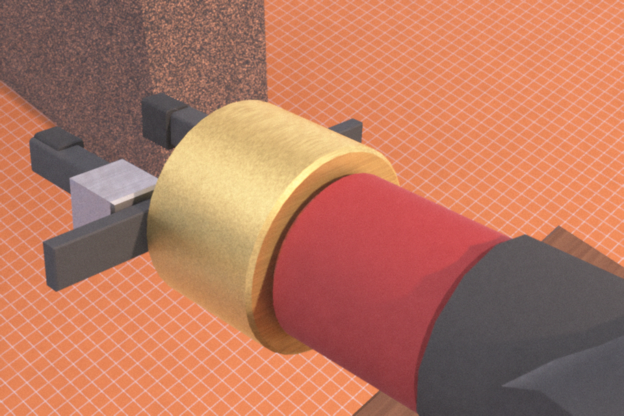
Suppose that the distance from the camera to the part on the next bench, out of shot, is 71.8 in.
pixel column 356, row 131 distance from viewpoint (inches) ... 15.7
